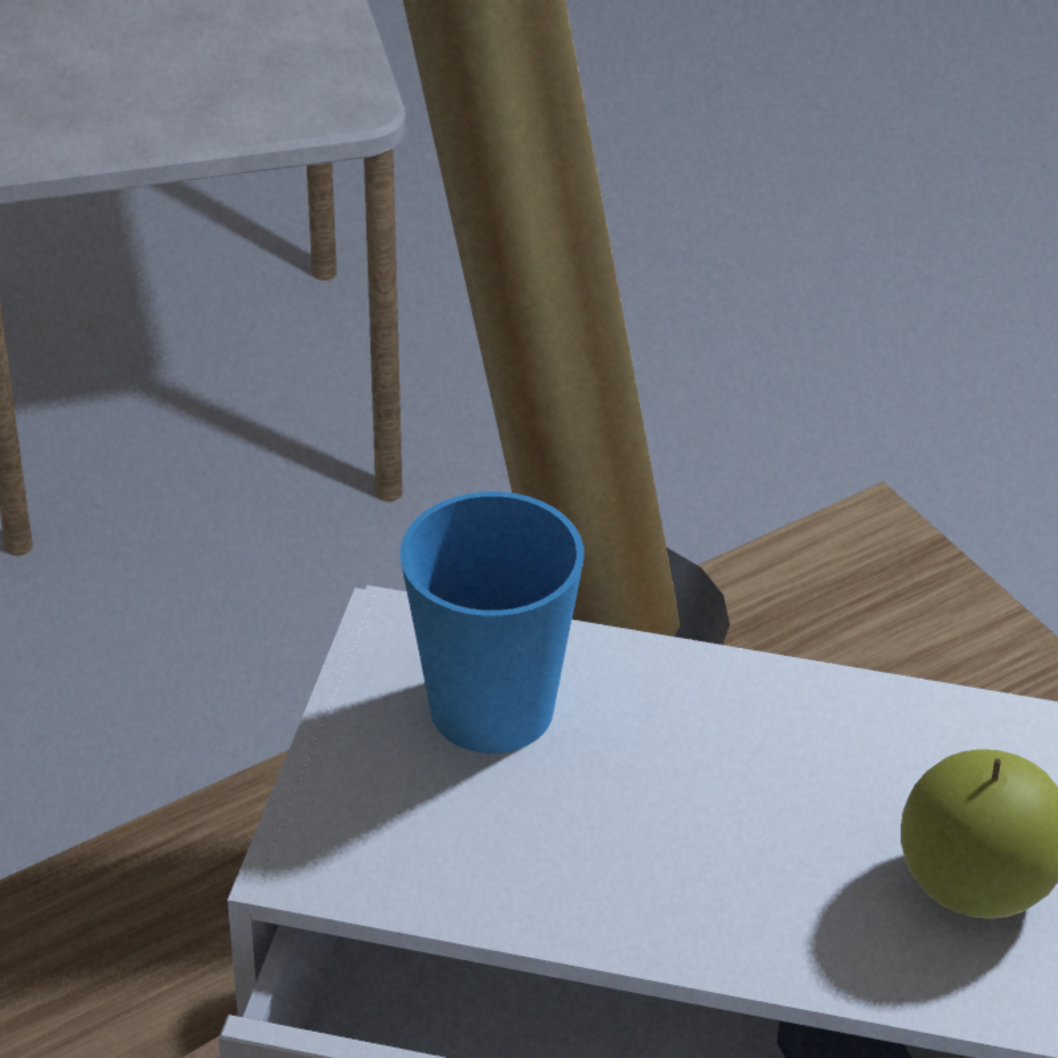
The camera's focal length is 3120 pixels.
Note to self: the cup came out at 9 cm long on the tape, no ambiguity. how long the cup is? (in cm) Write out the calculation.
Actual size = 9.0 cm, as given
So the length is 9.0 cm.
